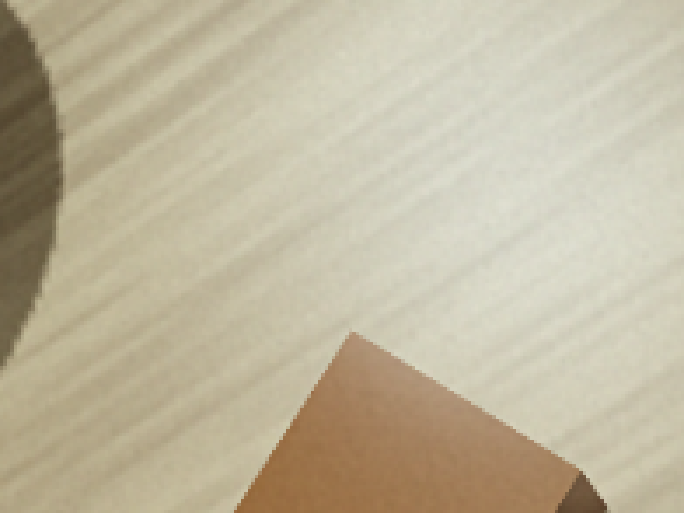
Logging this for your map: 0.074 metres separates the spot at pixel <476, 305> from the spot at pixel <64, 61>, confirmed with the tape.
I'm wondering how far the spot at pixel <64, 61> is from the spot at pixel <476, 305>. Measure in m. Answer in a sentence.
Taking depth into account, the spot at pixel <476, 305> and the spot at pixel <64, 61> are 0.074 metres apart.
